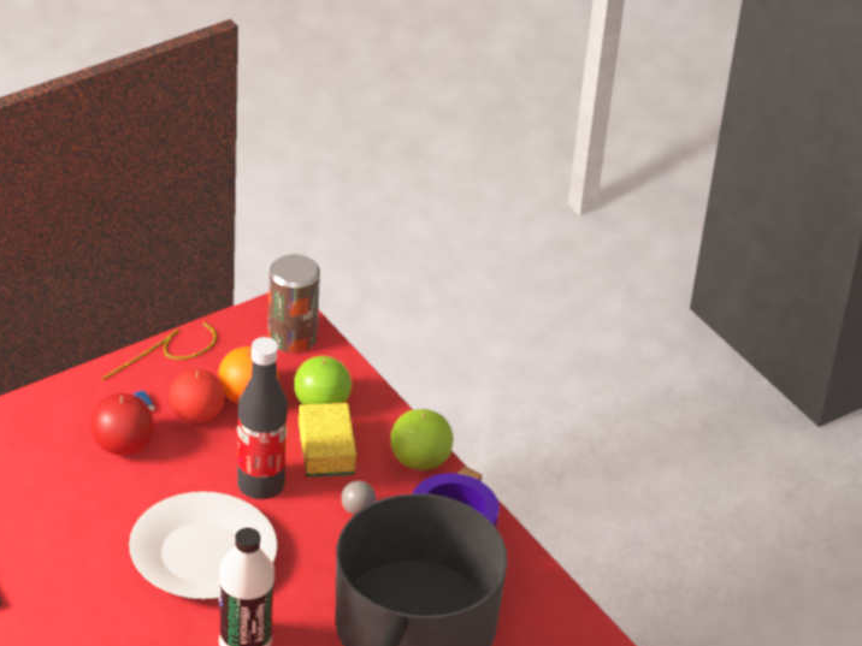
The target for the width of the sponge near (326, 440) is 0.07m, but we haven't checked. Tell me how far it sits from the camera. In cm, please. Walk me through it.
True size ≈ 6.5 cm
Edge pixels: (301, 442), (353, 437)
Apparent size = √((353 - 301)² + (442 - 437)²) = 52 px
Focal length ≈ 2720 px
Depth = focal length × true size / apparent size = 2720 × 6.5 / 52 = 340.0 cm
